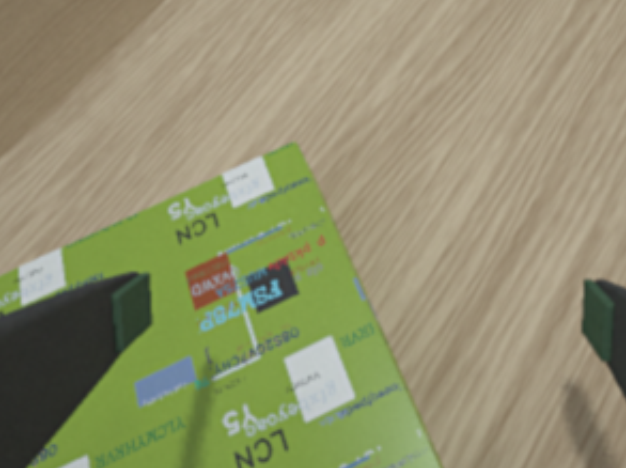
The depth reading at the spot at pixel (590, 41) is 9.9 inches.
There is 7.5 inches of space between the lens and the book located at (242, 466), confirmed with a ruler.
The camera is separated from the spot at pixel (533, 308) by 8.4 inches.
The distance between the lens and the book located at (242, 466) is 7.5 inches.
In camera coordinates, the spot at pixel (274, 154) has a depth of 9.3 inches.
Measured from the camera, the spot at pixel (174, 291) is 8.8 inches away.
